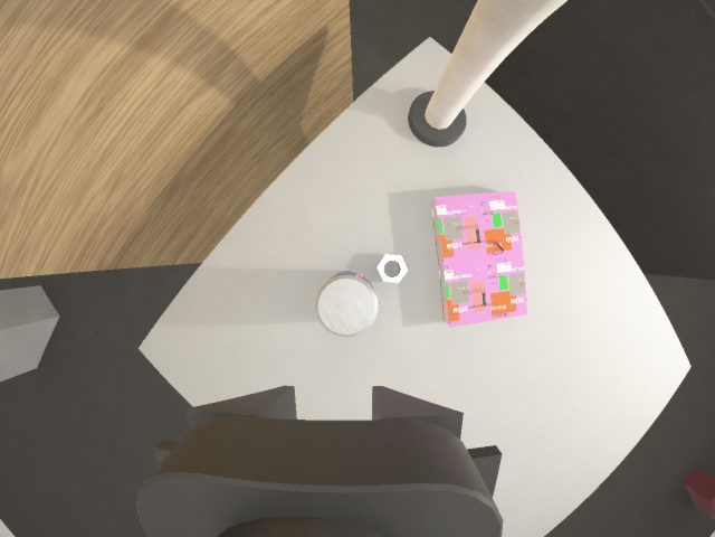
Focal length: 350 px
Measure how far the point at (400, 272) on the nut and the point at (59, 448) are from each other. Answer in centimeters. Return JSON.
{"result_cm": 231.4}

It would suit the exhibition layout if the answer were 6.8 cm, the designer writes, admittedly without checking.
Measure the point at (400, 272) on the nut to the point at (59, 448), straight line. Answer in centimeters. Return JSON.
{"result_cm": 231.4}

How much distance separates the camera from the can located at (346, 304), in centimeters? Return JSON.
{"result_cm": 39.9}

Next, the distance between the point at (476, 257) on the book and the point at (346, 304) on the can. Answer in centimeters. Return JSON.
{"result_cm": 20.5}

